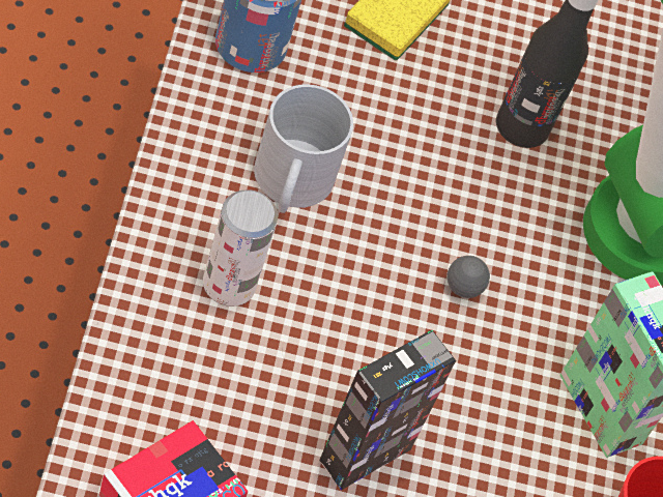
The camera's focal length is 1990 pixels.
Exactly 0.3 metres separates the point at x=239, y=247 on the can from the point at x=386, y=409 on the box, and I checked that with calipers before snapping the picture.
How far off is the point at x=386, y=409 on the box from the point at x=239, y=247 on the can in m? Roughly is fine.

0.3 metres.

